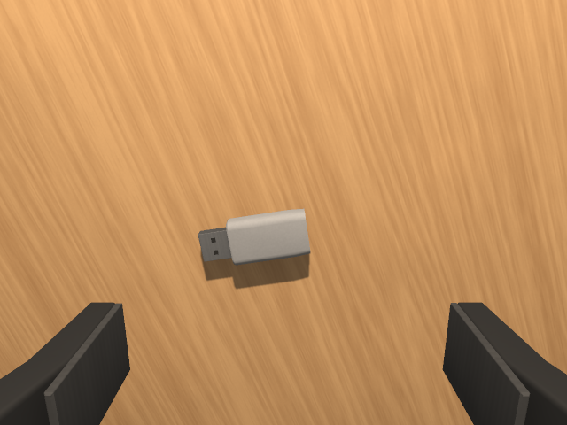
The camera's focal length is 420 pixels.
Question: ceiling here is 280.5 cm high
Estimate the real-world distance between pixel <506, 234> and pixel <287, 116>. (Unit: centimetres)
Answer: 10.3

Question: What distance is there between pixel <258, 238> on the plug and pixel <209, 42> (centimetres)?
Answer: 7.5

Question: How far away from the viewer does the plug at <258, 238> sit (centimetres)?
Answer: 16.5

